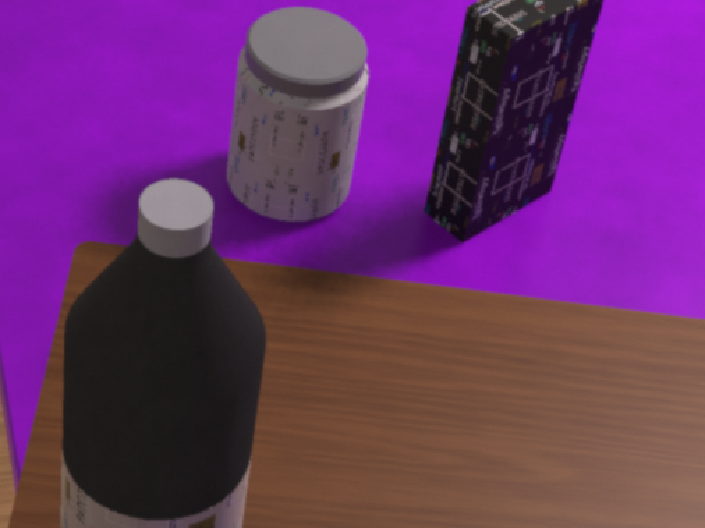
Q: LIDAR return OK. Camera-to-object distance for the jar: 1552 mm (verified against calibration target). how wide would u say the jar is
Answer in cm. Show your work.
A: Depth ≈ 155.2 cm, as given
Edges: (234, 107), (359, 121)
Span in the image = √((359 − 234)² + (121 − 107)²) = 126 px
Focal length ≈ 1780 px
Real span = depth × span in the image ÷ focal length = 155.2 × 126 ÷ 1780 = 11.0 cm
